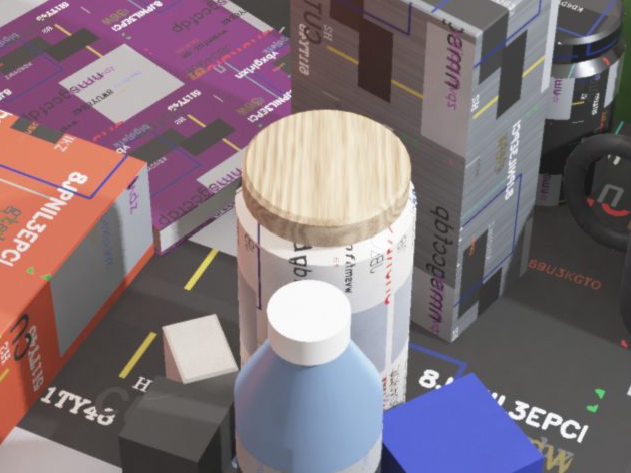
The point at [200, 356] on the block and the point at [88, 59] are 23 cm apart.
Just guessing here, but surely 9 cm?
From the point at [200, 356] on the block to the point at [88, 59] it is 23 cm.
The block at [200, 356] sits 81 cm from the camera.
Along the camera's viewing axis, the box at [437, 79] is 77 cm out.
